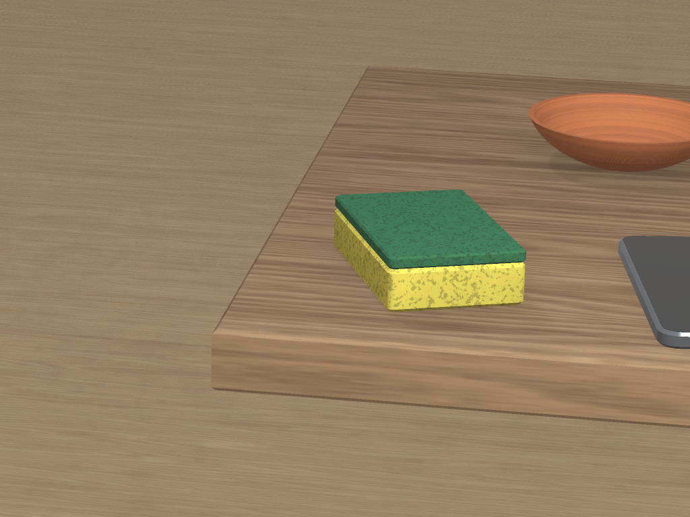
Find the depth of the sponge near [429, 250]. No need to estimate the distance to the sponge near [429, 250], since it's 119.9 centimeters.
119.9 centimeters
